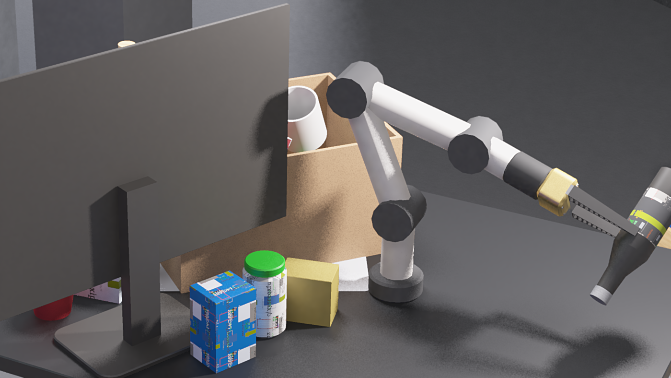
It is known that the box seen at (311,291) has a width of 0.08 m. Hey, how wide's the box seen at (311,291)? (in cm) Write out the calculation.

Actual size = 8.0 cm (as stated)
There's nothing to calculate: the width is 8.0 cm.
